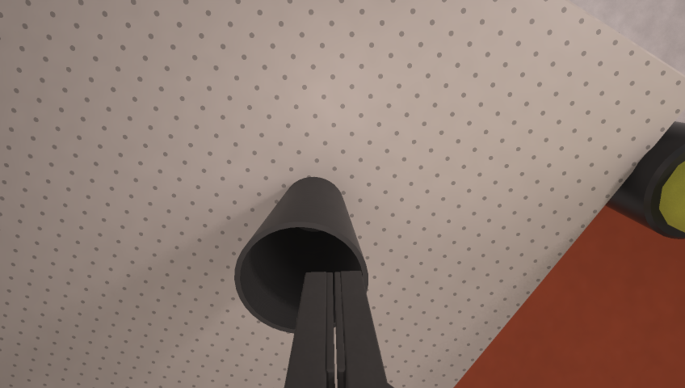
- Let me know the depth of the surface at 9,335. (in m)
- 0.32 metres
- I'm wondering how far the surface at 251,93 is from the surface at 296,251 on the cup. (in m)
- 0.122 metres
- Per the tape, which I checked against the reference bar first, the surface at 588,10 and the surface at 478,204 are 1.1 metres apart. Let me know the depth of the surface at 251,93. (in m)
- 0.249 metres
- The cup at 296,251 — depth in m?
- 0.258 metres
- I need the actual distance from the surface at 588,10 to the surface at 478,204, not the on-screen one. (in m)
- 1.1 metres
